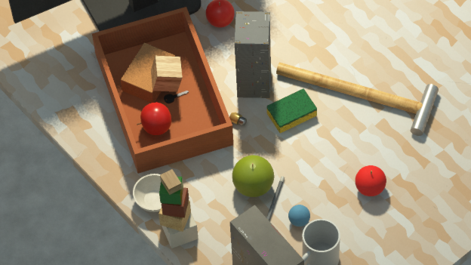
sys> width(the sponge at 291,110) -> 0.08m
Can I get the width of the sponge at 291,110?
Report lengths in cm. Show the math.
Physical span ≈ 8.0 cm (your figure)
Answer: 8.0 cm
